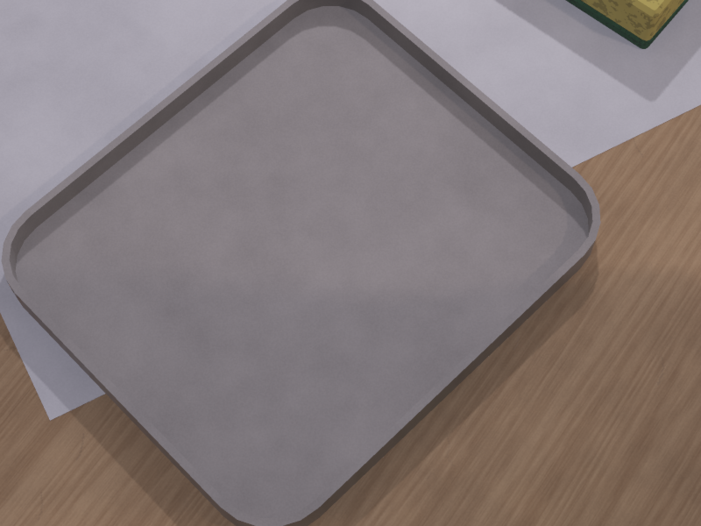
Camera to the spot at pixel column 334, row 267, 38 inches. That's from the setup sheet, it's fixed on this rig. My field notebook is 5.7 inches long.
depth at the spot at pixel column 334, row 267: 38 inches
